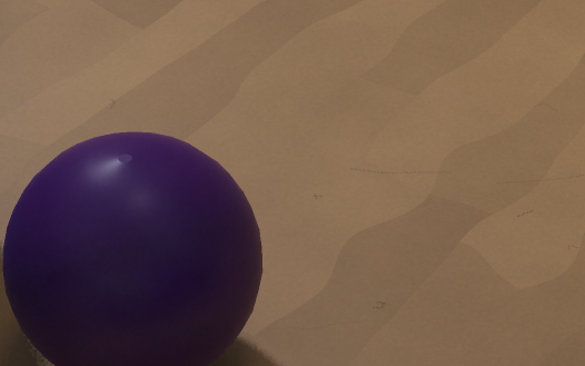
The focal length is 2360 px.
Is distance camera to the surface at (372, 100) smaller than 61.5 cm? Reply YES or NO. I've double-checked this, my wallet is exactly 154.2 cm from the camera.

YES

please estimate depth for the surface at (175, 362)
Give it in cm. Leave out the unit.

43.5

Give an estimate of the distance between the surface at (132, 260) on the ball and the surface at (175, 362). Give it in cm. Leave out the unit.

2.3

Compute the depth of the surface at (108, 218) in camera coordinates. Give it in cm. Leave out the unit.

42.6

